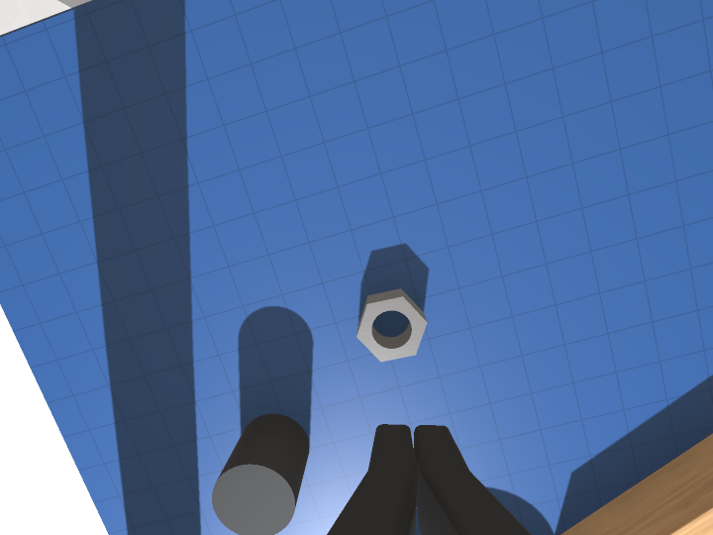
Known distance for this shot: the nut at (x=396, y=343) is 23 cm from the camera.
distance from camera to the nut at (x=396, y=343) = 23 cm
